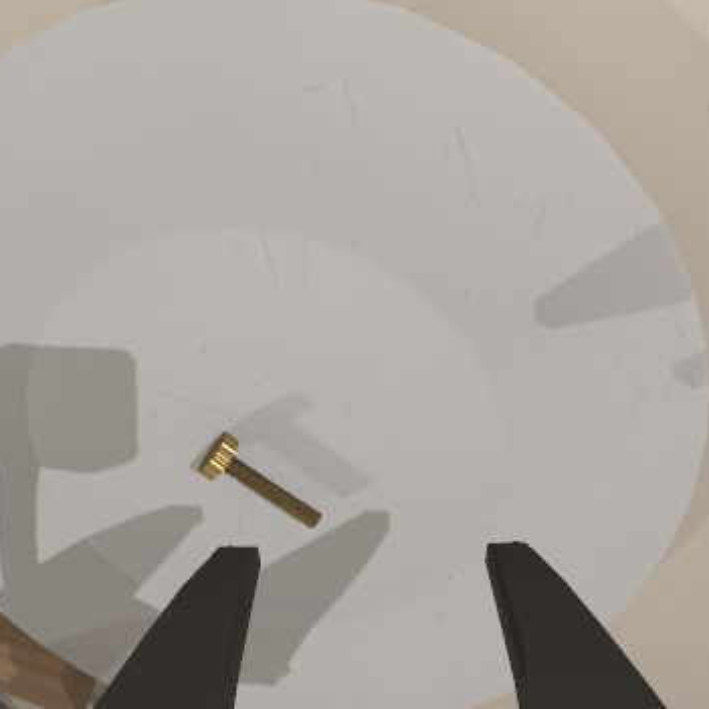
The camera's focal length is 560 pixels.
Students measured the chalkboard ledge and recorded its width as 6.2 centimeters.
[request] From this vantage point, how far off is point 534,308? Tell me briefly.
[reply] Close to 13.6 centimeters.
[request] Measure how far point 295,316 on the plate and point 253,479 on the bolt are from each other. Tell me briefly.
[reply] roughly 5 centimeters
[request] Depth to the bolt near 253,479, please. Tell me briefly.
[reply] Depth: 15.7 centimeters.
